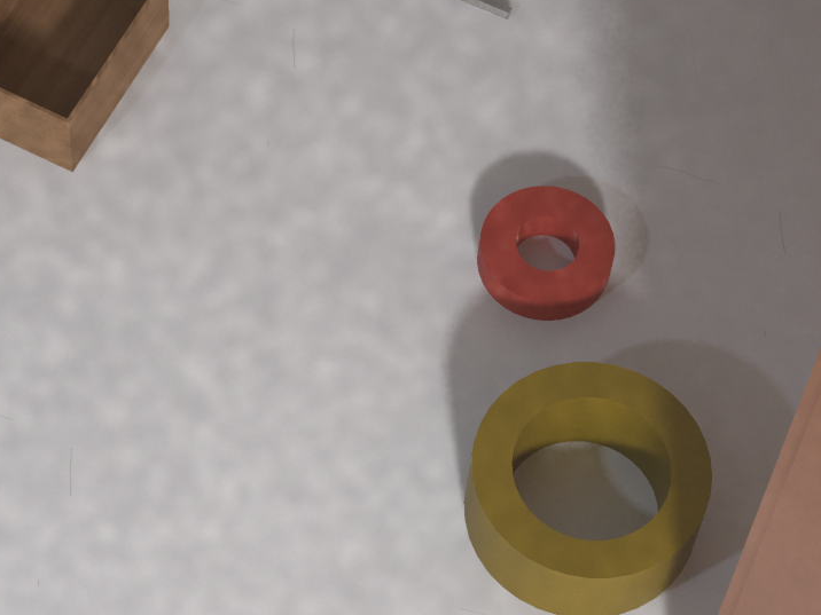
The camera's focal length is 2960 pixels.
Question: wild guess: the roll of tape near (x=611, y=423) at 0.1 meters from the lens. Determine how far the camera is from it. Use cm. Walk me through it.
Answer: Physical span ≈ 11.2 cm
Edges: (472, 452), (699, 527)
Span in the image = sqrt((699 - 472)^2 + (527 - 452)^2) = 239 px
Depth = focal length * physical span / span in the image = 2960 * 11.2 / 239 = 138.7 cm
